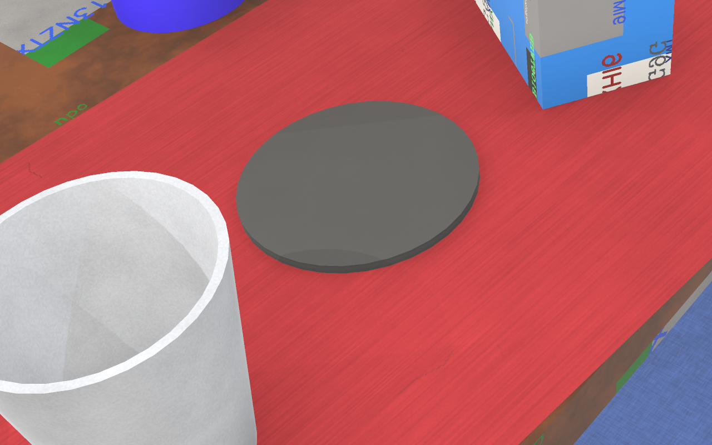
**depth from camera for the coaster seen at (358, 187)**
16.3 inches

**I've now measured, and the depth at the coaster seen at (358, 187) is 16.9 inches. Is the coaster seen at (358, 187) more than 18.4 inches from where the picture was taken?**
No

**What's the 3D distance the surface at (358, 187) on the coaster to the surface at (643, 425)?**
39.8 inches

